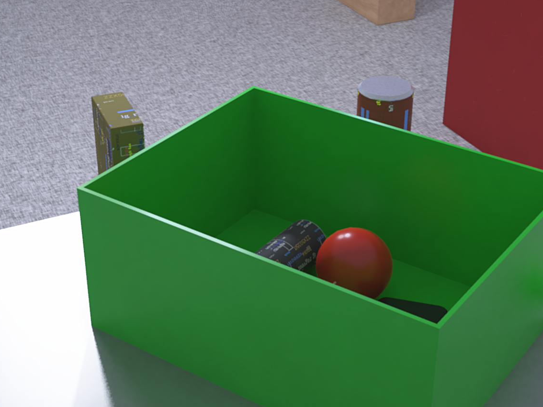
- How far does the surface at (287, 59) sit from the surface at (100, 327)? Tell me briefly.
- approx 116.6 inches
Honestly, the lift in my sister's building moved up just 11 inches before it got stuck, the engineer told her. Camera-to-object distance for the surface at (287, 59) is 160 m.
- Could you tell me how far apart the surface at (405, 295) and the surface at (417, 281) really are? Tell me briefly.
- roughly 1.2 inches
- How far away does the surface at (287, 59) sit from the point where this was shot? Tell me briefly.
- It looks closer to 157.8 inches, so I'd double-check that 160 m.
